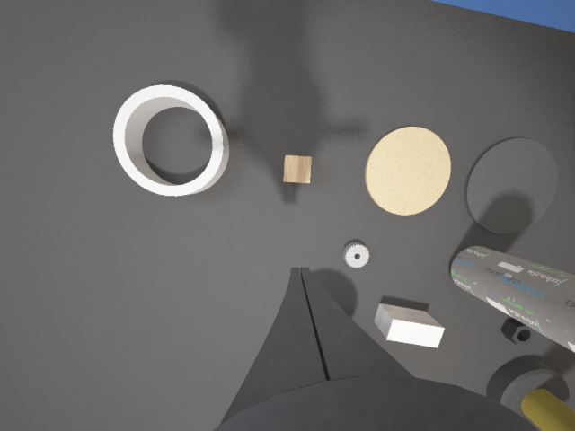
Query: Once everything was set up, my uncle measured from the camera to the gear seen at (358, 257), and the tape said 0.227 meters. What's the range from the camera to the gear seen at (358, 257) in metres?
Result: 0.227
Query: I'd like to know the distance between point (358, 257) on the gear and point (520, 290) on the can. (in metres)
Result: 0.128
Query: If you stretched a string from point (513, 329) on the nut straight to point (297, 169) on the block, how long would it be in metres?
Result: 0.321
